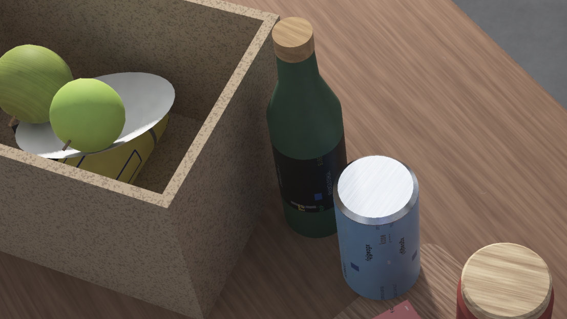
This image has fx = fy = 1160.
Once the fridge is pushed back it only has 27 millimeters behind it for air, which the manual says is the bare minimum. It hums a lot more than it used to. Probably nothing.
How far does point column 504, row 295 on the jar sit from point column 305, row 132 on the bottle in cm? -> 20.1 centimetres
